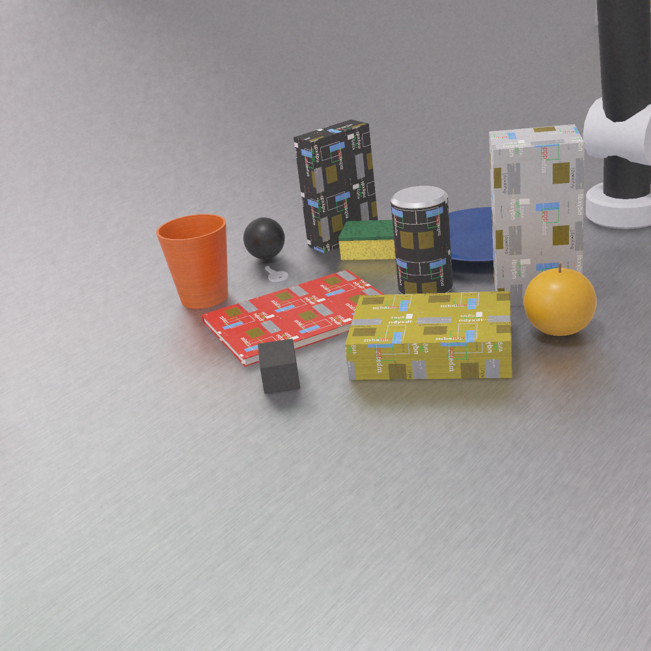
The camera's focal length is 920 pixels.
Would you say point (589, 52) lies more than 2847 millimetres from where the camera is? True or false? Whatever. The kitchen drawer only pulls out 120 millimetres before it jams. false
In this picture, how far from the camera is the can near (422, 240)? 1053 millimetres
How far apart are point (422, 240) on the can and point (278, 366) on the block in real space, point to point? 244 millimetres
